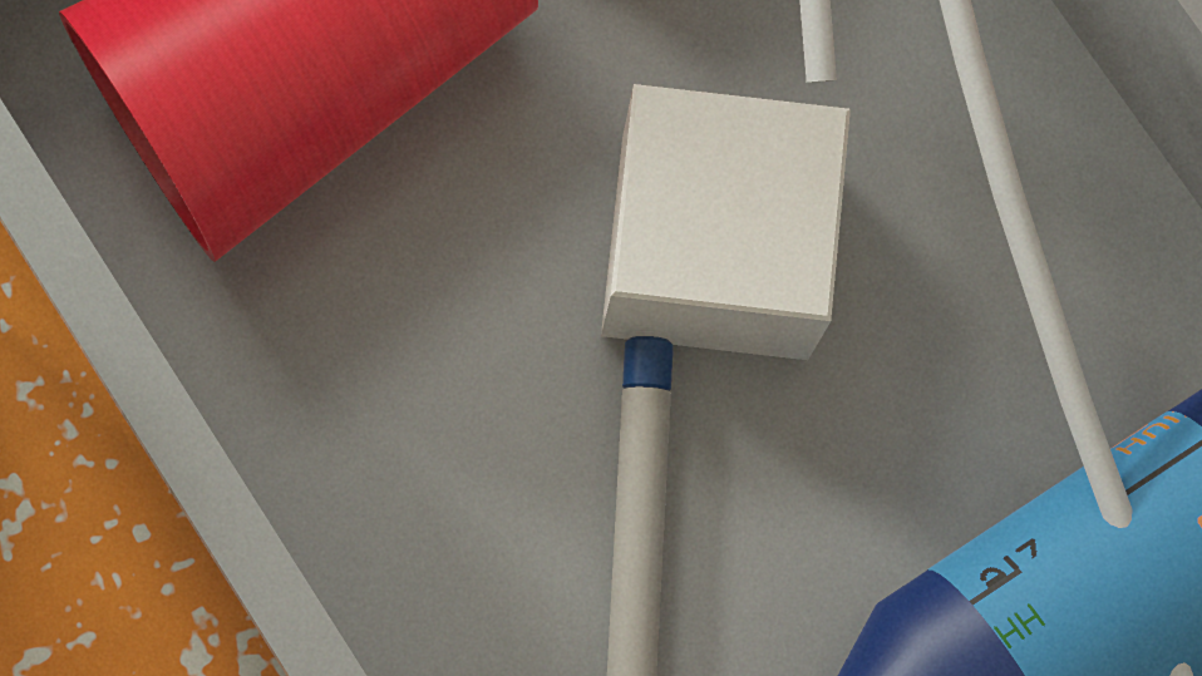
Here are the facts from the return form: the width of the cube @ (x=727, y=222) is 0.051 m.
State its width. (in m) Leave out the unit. 0.051
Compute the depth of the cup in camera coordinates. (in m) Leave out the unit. 0.734
